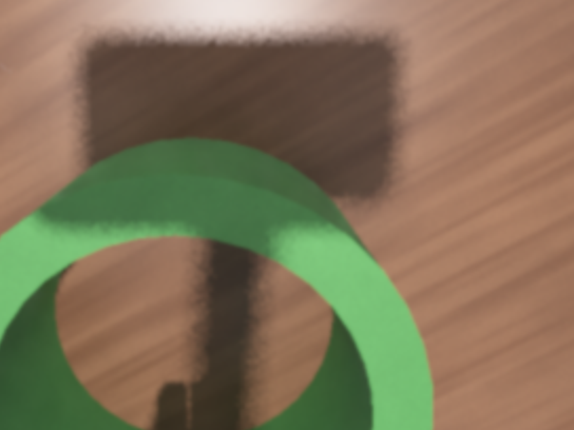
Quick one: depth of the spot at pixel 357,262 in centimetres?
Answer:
It's roughly 11.2cm from the lens.
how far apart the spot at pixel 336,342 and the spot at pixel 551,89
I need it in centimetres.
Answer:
approx 8.3cm
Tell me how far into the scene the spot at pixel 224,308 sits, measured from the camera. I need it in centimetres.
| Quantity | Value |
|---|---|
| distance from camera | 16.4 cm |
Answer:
From what you told me, 16.4cm.
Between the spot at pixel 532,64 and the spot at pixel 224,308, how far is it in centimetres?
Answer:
It comes to 10.1cm.
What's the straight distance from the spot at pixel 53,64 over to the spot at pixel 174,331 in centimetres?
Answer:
7.8cm
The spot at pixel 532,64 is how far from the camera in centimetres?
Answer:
15.4cm from the camera.
